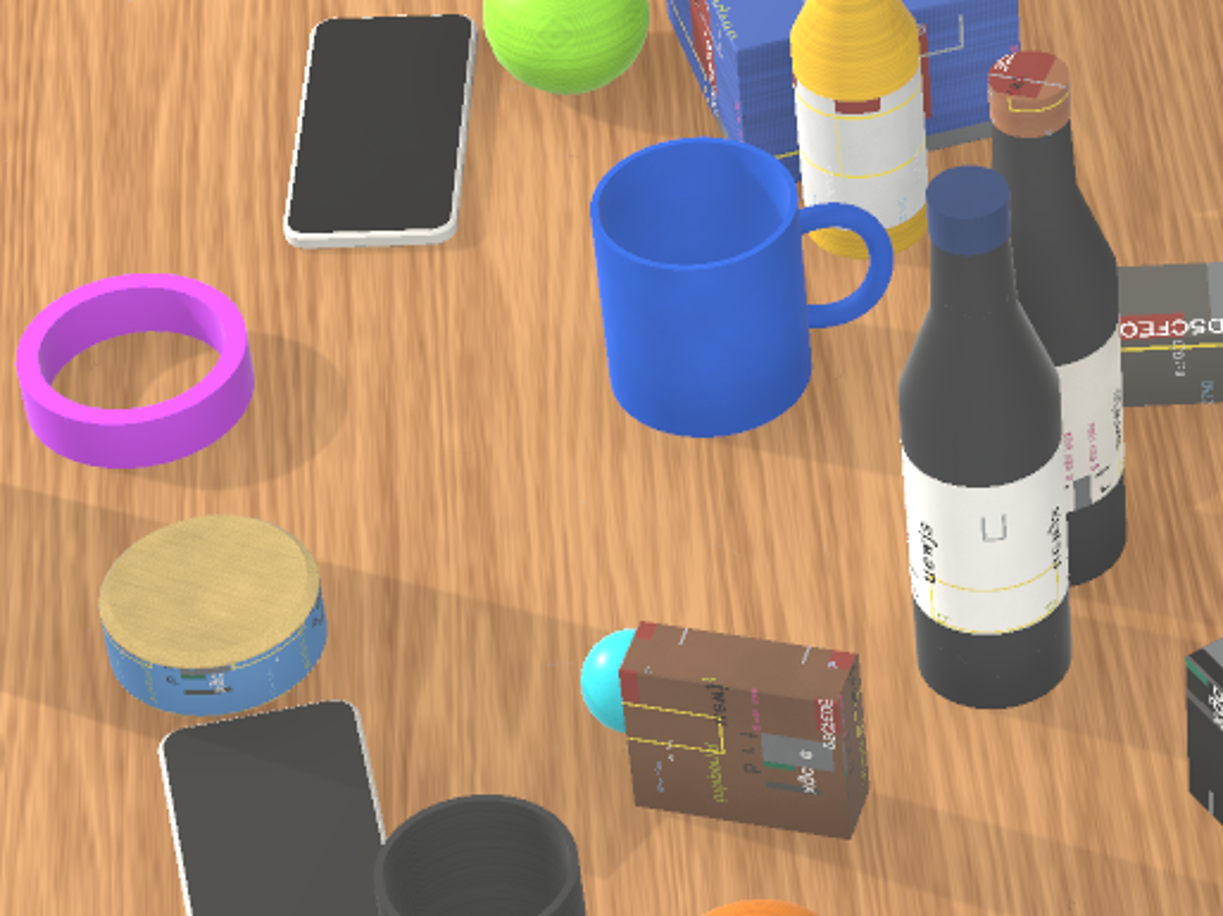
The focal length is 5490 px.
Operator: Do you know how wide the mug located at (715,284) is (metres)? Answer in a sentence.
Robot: For the mug located at (715,284), the width is 0.12 m.
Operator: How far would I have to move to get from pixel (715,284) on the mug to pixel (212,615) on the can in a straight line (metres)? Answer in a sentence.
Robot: Taking depth into account, pixel (715,284) on the mug and pixel (212,615) on the can are 0.24 m apart.
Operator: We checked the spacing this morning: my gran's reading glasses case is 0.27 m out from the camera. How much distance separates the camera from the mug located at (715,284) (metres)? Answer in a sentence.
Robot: The depth of the mug located at (715,284) is 2.16 m.
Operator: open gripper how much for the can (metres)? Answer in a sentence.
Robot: The physical width of the can comes out to 0.08 m.
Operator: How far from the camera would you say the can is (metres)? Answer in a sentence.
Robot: The camera sees the can at a depth of 2.1 m.
